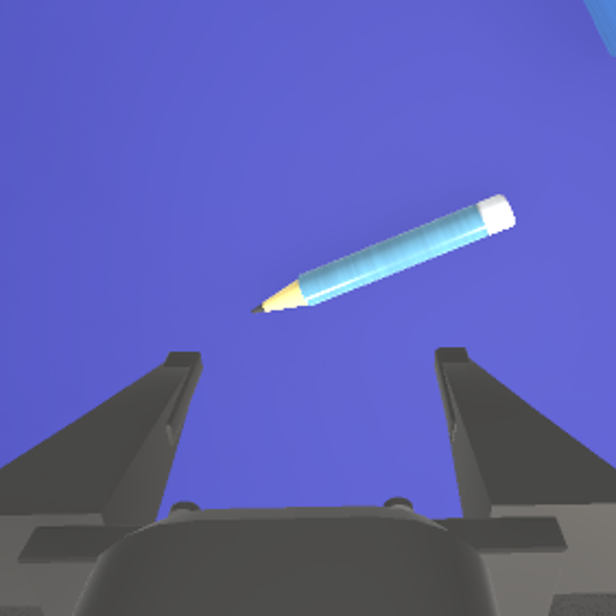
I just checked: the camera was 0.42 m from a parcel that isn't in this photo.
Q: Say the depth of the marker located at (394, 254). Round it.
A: 0.18 m
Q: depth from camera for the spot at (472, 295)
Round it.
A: 0.21 m
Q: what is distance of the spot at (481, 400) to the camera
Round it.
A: 0.12 m
